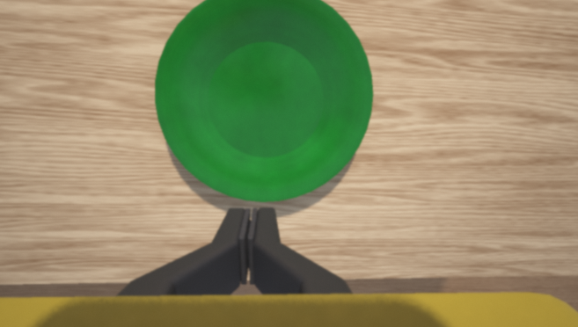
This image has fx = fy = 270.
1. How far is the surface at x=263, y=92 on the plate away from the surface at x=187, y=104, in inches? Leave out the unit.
2.8
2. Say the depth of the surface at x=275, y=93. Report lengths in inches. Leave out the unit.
10.1
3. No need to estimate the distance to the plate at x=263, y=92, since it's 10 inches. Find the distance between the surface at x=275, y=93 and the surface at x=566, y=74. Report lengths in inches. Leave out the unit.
11.8
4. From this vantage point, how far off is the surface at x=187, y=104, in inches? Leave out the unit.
9.6
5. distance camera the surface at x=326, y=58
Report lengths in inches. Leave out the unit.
9.6
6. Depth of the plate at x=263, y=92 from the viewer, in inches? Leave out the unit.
10
